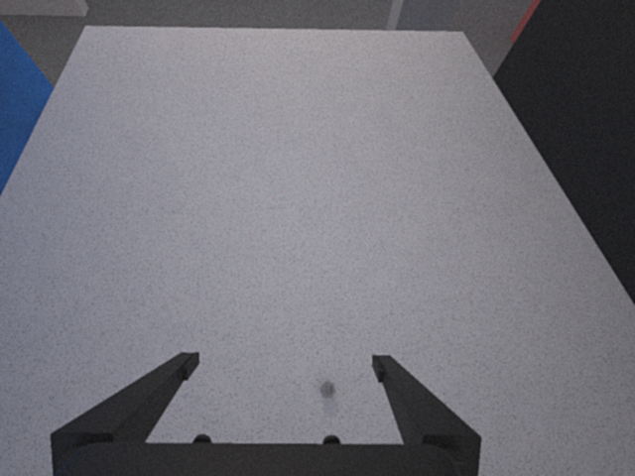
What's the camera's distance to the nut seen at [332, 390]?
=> 26.6 cm
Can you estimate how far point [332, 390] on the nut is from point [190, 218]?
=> 25 cm
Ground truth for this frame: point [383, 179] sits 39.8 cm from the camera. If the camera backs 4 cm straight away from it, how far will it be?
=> 43.8 cm
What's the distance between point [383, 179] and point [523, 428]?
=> 30.6 cm
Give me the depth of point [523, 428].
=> 26.7 cm
